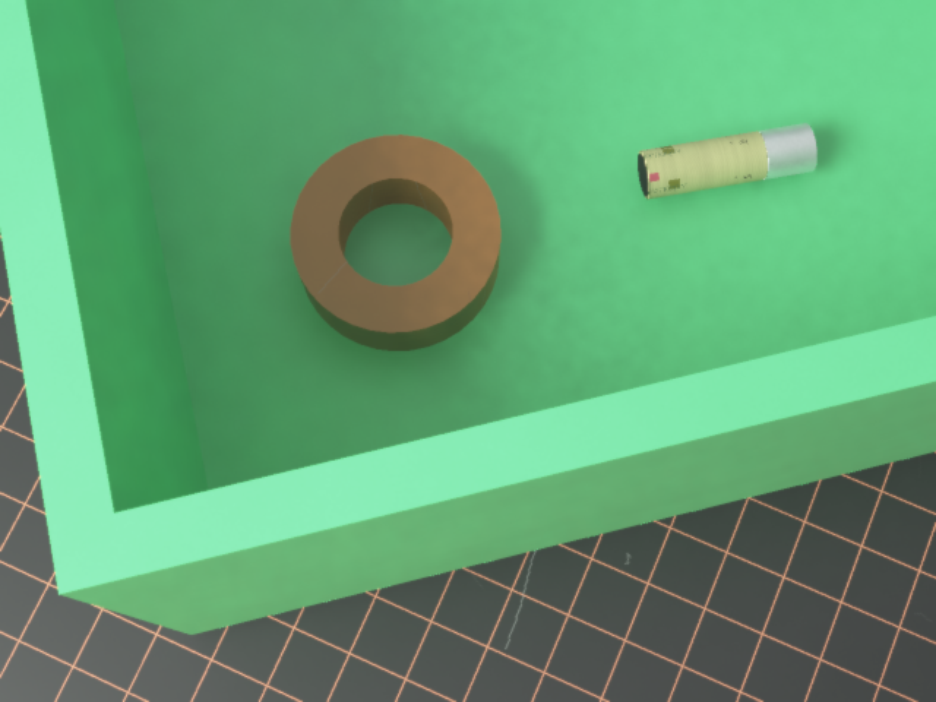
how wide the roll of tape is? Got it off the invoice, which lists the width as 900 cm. It looks closer to 5.8 cm, so I'd double-check that 900 cm.
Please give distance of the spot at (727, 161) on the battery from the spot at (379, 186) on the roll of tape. My estimate is 10 cm.
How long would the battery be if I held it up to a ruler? Around 5.1 cm, longest side.
